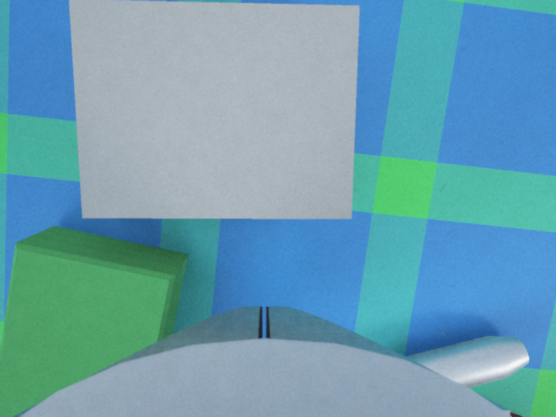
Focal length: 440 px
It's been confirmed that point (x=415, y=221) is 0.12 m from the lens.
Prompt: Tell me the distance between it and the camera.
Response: That's given as 0.12 m.

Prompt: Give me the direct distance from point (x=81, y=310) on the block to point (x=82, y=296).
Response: 0.003 m

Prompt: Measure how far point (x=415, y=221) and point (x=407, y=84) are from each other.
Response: It comes to 0.036 m.

